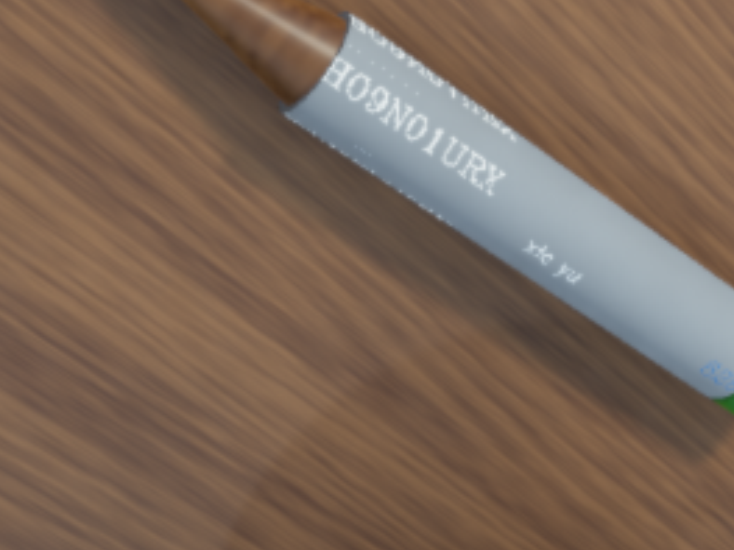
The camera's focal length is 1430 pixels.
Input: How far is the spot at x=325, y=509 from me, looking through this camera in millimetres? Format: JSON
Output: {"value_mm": 242}
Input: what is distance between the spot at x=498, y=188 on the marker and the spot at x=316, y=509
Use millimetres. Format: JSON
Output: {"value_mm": 69}
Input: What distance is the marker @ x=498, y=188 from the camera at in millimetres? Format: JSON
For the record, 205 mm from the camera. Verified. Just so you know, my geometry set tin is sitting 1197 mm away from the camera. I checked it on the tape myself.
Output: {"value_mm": 205}
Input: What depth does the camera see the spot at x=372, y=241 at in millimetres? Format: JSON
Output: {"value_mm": 223}
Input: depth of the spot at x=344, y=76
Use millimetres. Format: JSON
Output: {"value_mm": 194}
